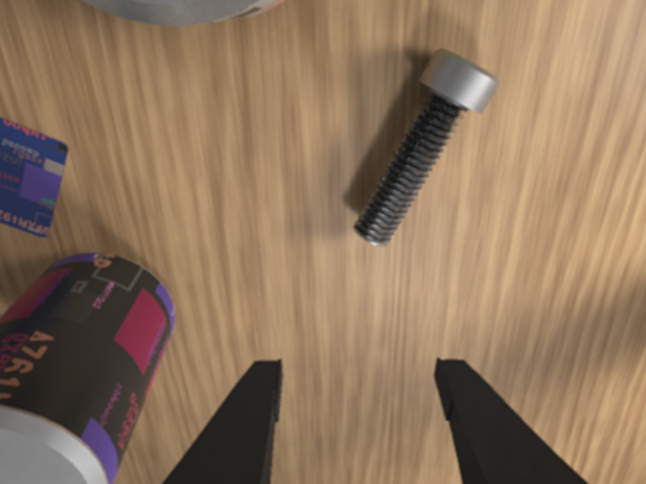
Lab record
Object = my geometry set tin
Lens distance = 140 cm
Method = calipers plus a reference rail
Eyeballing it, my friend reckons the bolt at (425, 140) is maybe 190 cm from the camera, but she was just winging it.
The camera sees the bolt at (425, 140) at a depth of 19.9 cm.
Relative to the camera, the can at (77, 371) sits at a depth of 17 cm.
